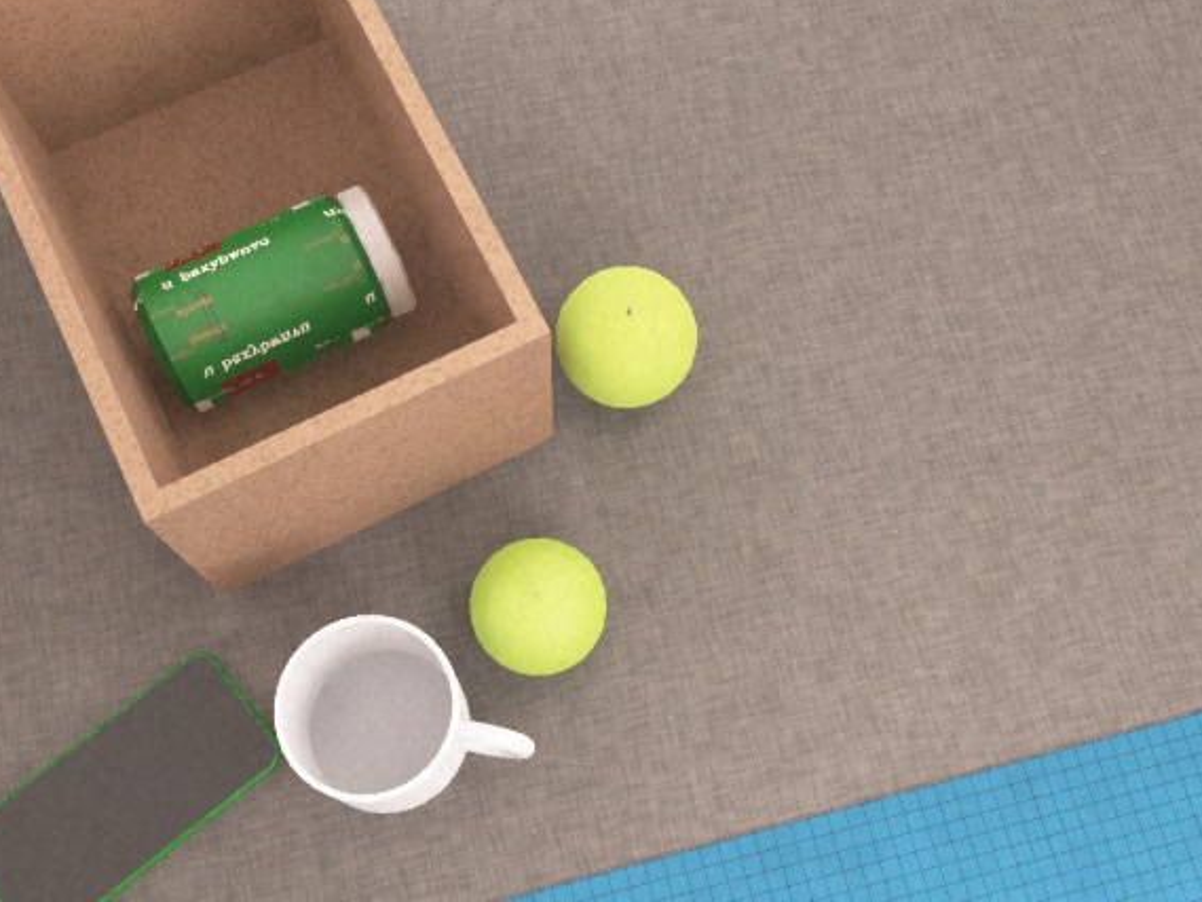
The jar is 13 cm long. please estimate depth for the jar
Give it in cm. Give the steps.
True span ~ 13.0 cm (as stated)
Opposite edges: (155, 351), (392, 243)
Span in the image = sqrt((392 - 155)**2 + (351 - 243)**2) = 260 px
Focal length ~ 1570 px
Depth = focal length * true span / span in the image = 1570 * 13.0 / 260 = 78.5 cm
